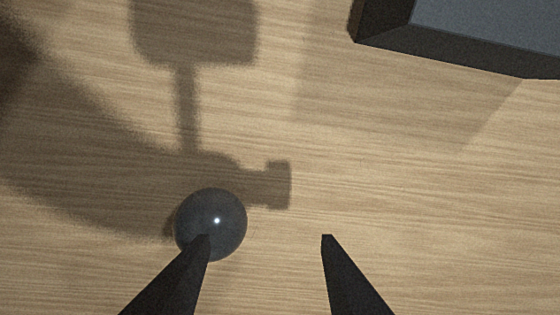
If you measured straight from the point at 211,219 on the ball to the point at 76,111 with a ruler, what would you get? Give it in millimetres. 160
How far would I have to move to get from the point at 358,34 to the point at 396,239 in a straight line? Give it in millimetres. 226
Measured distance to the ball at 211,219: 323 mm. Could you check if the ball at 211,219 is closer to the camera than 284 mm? No
